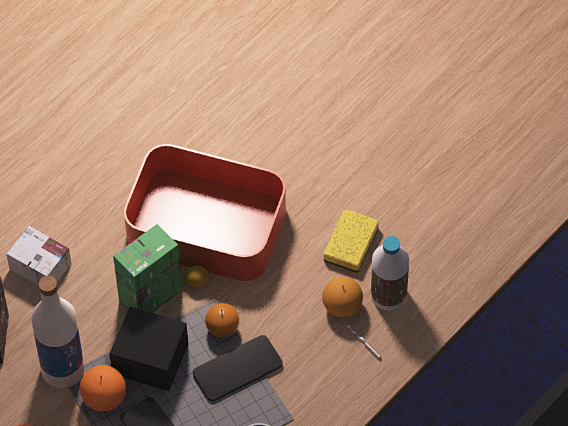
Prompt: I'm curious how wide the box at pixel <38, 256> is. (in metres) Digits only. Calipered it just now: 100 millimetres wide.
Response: 0.1

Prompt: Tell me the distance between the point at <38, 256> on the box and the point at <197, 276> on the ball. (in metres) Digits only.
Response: 0.28

